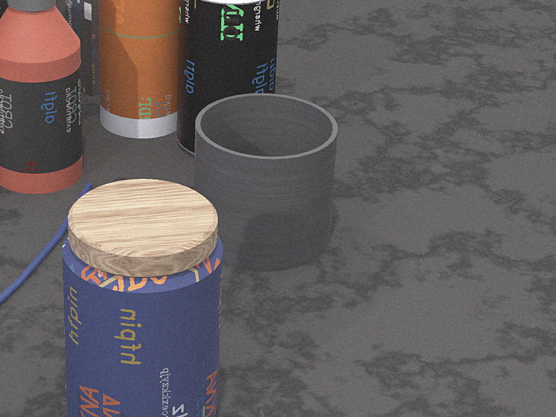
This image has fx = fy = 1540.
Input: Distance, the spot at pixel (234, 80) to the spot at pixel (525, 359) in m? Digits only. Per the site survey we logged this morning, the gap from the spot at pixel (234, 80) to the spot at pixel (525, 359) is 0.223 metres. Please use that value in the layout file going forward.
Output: 0.223
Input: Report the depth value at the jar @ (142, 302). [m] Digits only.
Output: 0.584
